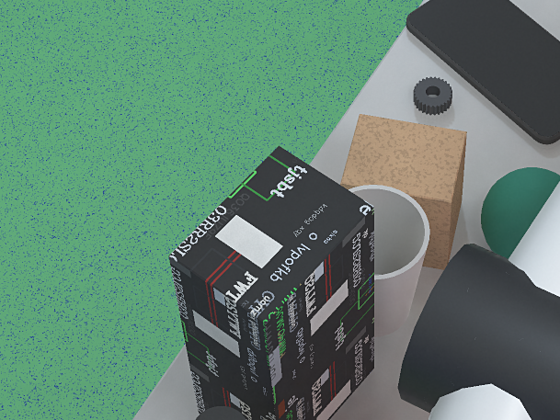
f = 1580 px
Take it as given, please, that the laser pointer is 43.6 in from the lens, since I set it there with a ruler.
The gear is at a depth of 44.5 in.
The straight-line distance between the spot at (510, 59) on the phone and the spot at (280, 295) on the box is 14.9 in.
